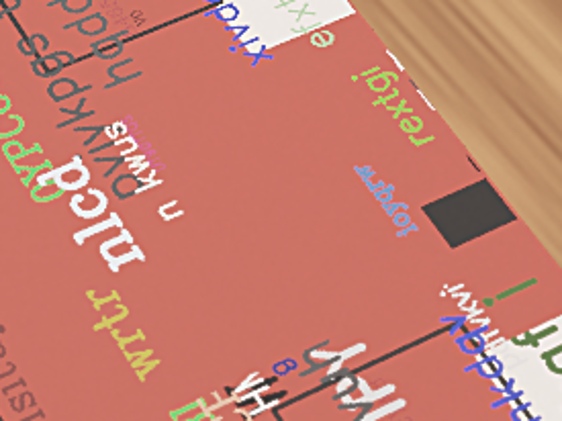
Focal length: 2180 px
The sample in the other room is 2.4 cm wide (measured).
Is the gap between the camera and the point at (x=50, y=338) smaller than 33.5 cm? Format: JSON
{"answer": true}
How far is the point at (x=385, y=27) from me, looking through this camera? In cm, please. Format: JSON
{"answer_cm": 34.9}
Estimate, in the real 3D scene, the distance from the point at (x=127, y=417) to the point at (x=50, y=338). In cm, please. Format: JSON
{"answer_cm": 1.3}
